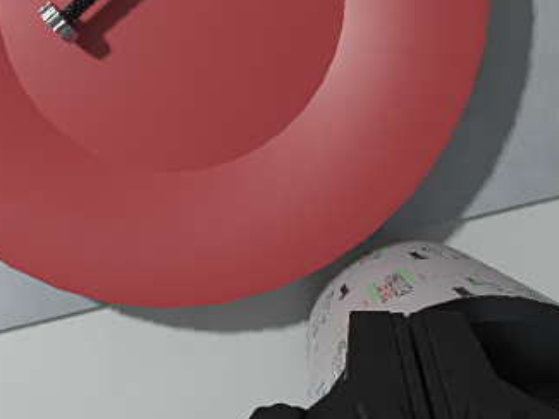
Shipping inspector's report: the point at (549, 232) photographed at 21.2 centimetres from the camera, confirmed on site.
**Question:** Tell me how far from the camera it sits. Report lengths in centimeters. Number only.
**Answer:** 21.2

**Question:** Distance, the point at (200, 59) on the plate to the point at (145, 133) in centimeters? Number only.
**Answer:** 2.8

